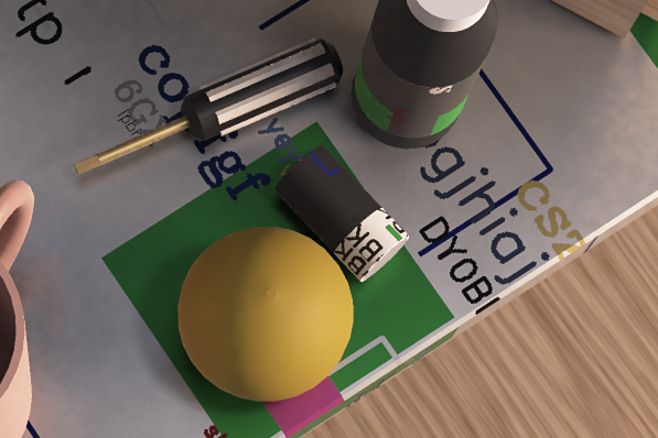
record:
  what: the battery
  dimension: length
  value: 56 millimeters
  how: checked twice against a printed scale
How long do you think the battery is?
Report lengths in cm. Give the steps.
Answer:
True size ≈ 5.6 cm (from the question)
No estimate is needed, so the answer is 5.6 cm.
